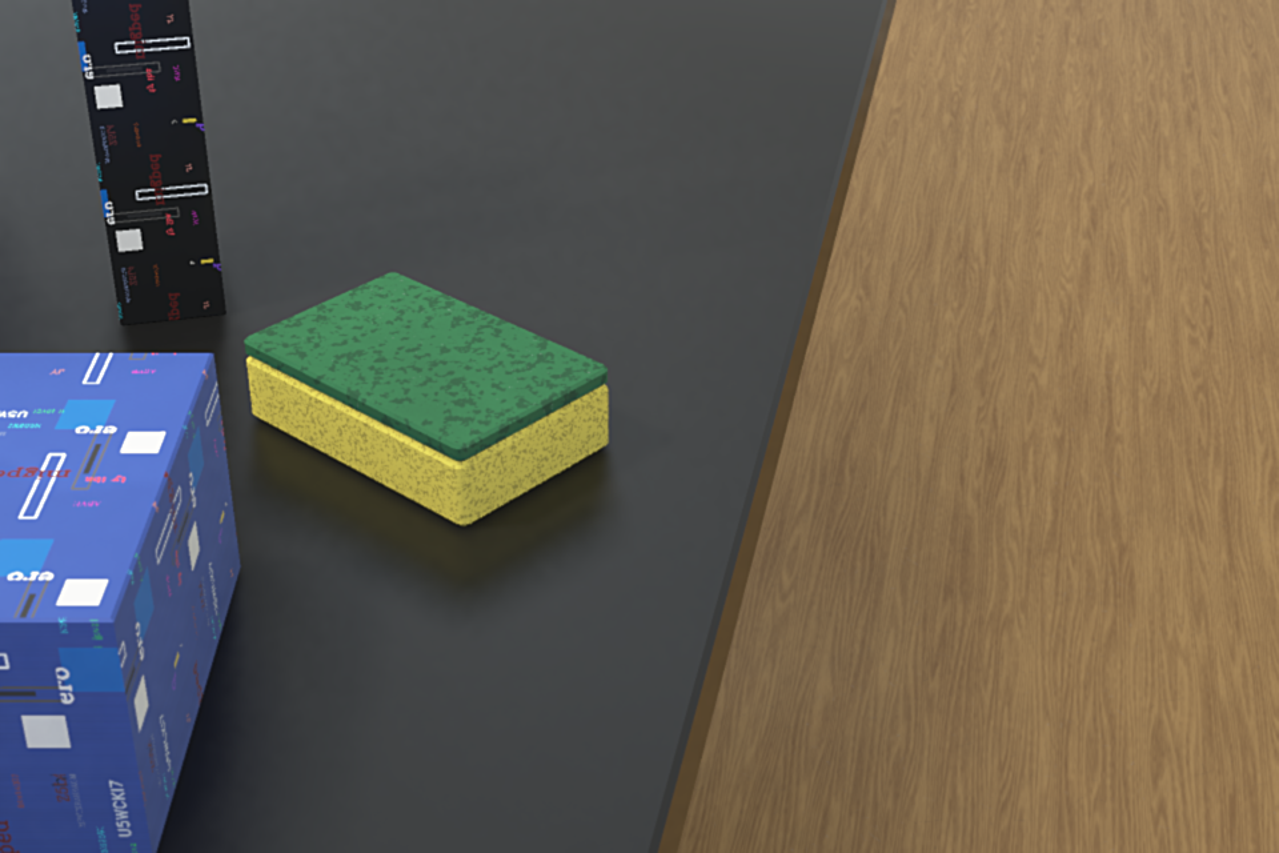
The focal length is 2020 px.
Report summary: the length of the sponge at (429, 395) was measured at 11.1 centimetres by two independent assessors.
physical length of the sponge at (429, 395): 11.1 centimetres
